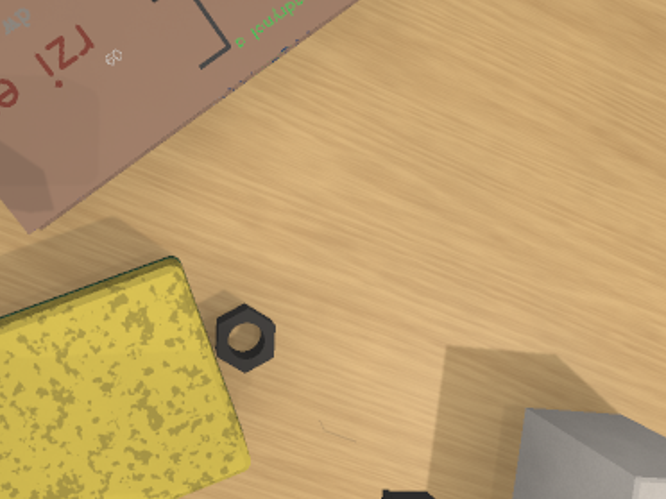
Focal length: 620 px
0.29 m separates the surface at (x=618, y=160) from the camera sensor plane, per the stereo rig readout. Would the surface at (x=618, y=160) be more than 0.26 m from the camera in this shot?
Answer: Yes.
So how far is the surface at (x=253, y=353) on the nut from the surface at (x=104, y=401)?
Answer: 0.06 m.
